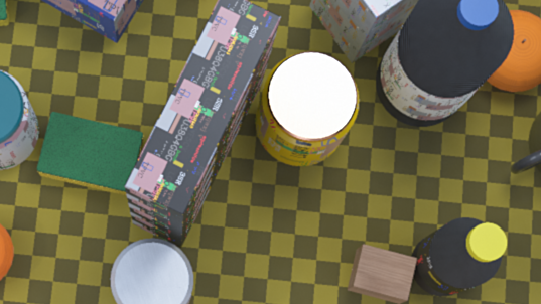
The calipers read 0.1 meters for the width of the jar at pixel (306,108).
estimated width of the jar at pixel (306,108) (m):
0.1
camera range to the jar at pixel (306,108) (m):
1.68
